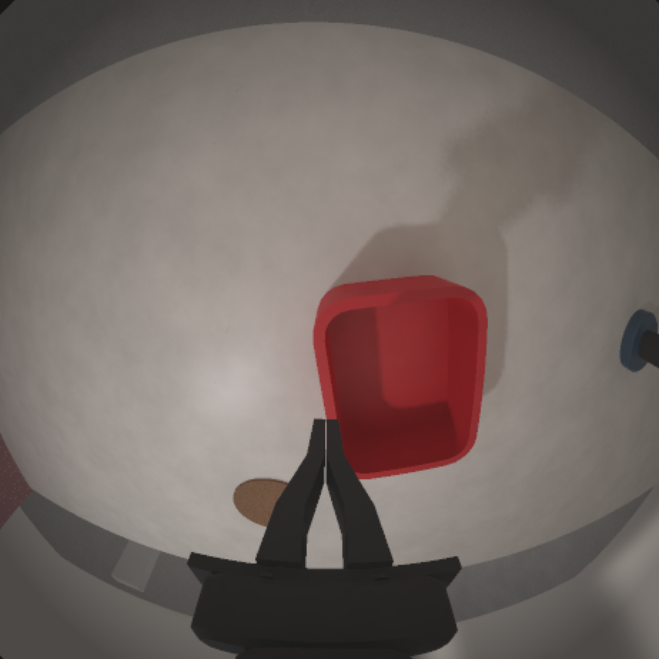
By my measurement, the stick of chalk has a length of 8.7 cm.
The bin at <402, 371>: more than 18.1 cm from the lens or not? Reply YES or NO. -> YES.
